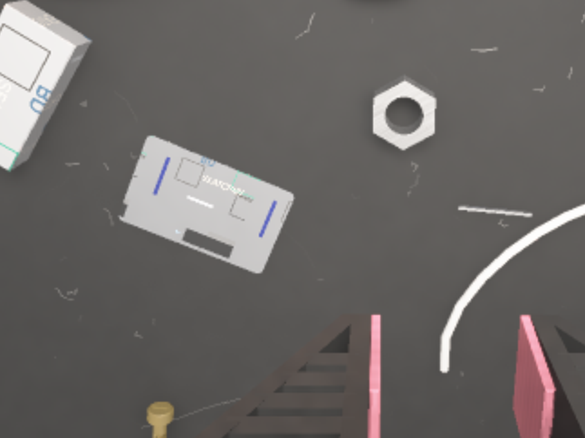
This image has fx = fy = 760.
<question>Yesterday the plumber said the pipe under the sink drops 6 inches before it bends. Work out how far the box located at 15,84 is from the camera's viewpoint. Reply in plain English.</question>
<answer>That's 16 inches.</answer>
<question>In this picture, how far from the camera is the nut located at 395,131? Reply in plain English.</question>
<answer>Depth: 16 inches.</answer>
